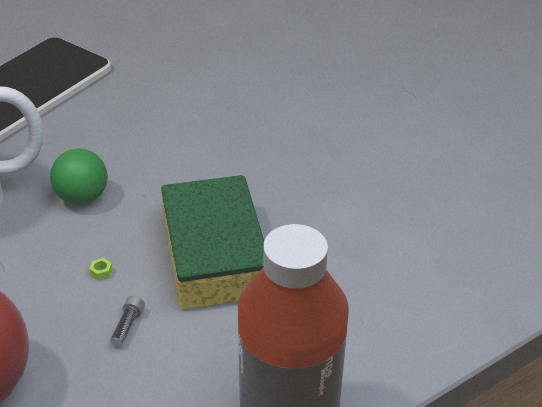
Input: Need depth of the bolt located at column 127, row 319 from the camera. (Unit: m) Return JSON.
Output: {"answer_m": 0.562}
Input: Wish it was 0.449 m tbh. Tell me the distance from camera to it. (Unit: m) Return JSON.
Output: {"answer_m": 0.562}
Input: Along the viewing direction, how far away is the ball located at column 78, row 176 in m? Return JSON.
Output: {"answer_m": 0.629}
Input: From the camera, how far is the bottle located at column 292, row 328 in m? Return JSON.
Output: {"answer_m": 0.432}
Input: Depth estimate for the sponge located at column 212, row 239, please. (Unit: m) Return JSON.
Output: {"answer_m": 0.584}
